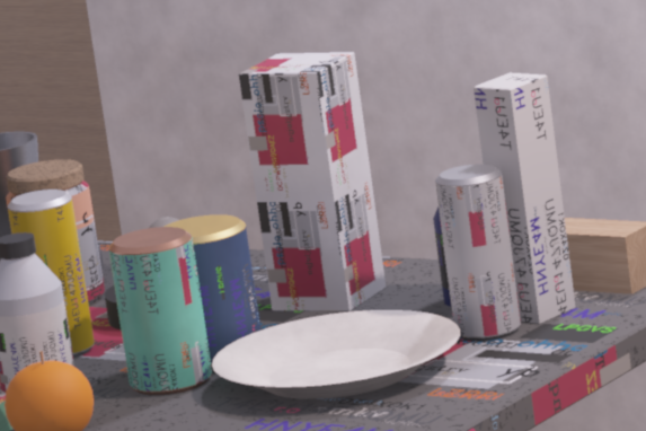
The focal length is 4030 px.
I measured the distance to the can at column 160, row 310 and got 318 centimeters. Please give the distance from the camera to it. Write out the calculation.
Distance from the camera = 318.0 cm (as stated)
Answer: 318.0 cm
